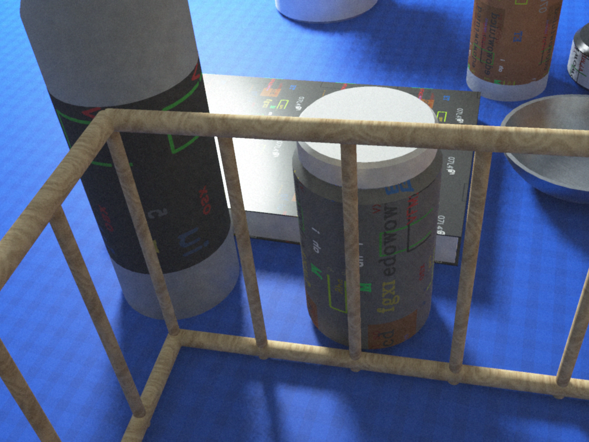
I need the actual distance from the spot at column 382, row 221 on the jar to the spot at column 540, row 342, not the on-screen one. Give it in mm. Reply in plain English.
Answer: It comes to 132 millimeters.
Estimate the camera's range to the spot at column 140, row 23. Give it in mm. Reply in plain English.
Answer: I'd estimate 282 millimeters.
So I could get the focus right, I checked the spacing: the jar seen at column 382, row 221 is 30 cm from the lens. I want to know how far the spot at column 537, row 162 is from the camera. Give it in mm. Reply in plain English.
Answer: The depth is 472 millimeters.
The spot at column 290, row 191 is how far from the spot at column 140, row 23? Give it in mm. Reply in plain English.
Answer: 182 millimeters
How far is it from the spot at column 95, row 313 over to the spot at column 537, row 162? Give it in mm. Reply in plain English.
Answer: 328 millimeters
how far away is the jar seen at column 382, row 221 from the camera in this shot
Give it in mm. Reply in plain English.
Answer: 300 millimeters.
